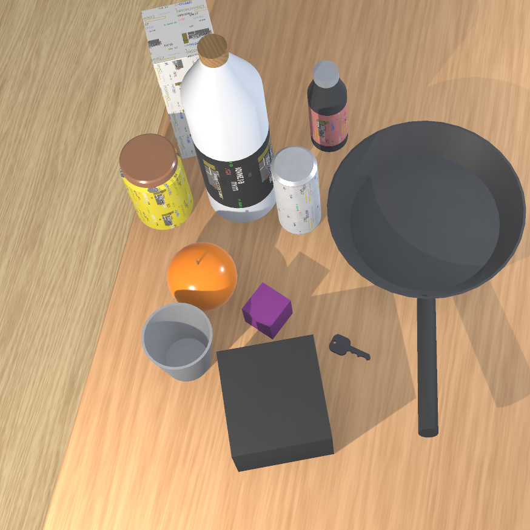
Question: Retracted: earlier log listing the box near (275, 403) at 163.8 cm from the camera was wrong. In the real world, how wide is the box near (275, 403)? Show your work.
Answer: Depth ≈ 119.1 cm
Endpoints: (225, 412), (323, 394)
Apparent span = √((323 − 225)² + (412 − 394)²) = 100 px
Focal length ≈ 1090 px
Physical span = depth × apparent span ÷ focal length = 119.1 × 100 ÷ 1090 = 10.9 cm
